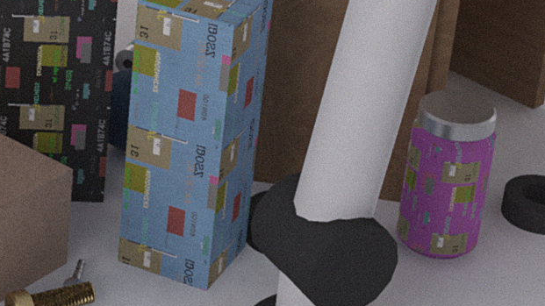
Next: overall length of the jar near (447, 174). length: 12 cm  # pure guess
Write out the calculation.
Distance ≈ 141.4 cm
Endpoints: (431, 257), (461, 91)
Apparent span = √((461 − 431)² + (257 − 91)²) = 169 px
Focal length ≈ 1930 px
True span = distance × apparent span ÷ focal length = 141.4 × 169 ÷ 1930 = 12.4 cm
